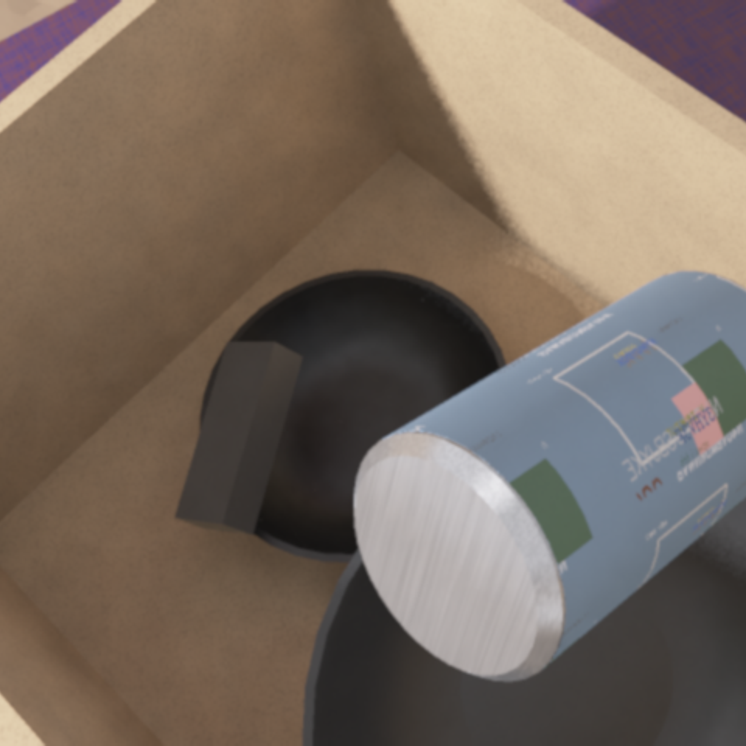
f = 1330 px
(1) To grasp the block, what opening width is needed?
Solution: 3 cm
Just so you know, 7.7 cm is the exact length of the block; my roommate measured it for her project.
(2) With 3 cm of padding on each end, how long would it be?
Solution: 13.7 cm
